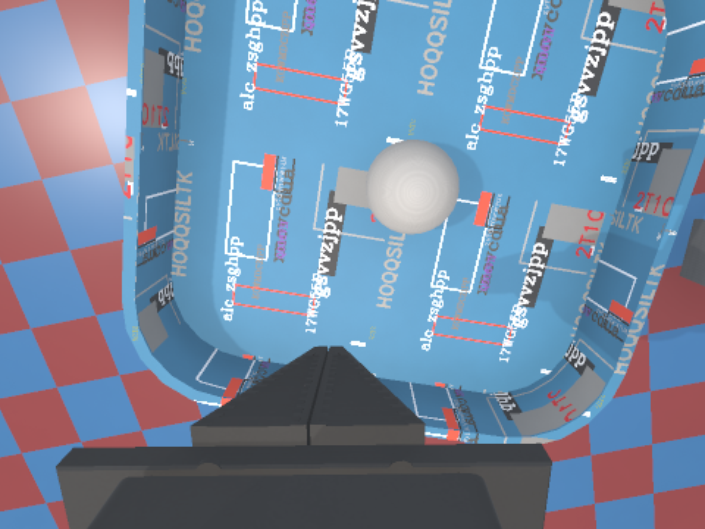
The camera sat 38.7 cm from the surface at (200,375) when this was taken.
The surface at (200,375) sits 38.7 cm from the camera.
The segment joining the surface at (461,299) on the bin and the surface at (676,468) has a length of 31.6 cm.
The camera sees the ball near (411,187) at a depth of 31.7 cm.
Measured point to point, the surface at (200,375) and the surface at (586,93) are 40.7 cm apart.
